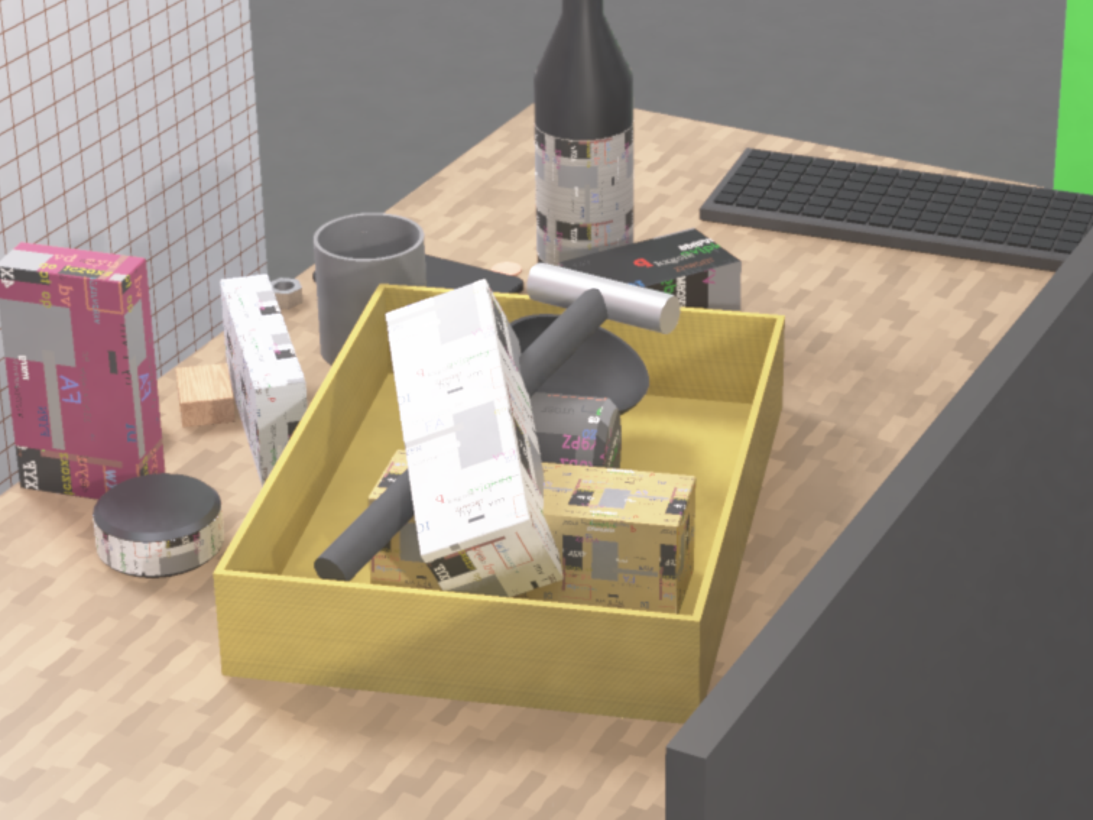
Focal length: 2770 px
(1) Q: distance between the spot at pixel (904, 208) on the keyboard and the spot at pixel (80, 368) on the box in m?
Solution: approx. 0.74 metres
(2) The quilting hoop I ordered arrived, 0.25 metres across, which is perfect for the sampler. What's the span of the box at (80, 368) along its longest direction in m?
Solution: approx. 0.18 metres
